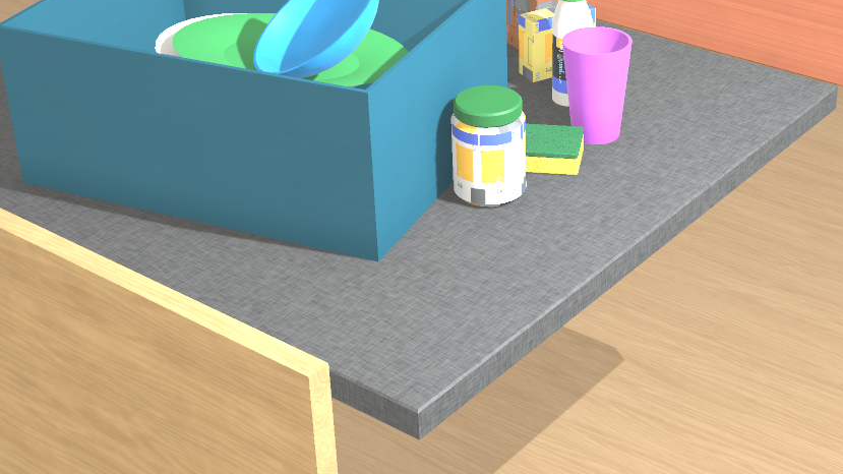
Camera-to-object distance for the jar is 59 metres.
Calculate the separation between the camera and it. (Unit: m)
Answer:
Roughly 1.45 metres. The 59 metres figure must have the wrong number or unit.
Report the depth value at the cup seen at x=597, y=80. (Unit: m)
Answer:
approximately 1.55 metres
